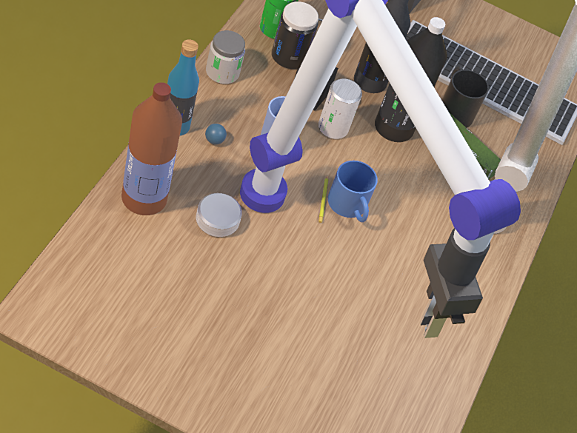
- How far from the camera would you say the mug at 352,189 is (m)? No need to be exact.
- About 2.3 m.
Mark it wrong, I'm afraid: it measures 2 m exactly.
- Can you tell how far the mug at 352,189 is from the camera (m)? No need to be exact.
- 2 m.
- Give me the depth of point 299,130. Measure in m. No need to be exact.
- About 1.8 m.
